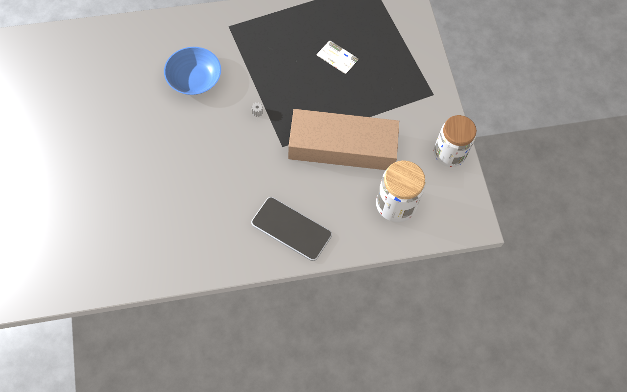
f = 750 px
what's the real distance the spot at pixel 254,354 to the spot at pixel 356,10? 0.96 m
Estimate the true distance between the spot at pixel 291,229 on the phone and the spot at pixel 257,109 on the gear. 0.29 m
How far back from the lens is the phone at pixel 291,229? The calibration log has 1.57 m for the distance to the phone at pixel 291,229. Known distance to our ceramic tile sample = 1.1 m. 1.57 m
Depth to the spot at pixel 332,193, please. 1.62 m
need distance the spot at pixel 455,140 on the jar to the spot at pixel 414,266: 0.71 m
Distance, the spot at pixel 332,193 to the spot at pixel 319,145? 0.11 m
